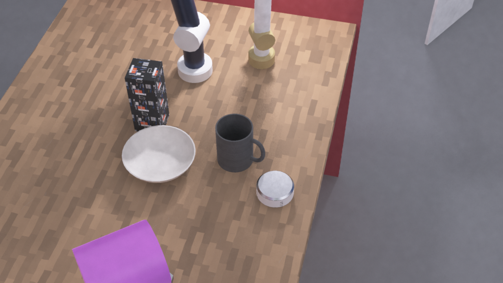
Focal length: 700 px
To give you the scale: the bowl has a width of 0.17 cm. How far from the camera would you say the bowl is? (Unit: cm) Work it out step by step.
0.17 cm can't be right, so I'll go by the picture.
Actual span ≈ 17.0 cm
Opposite edges: (122, 154), (195, 154)
Span in pixels = 195 - 122 = 73 px
Distance from the camera = focal length × actual span / span in pixels = 700 × 17.0 / 73 = 163.0 cm
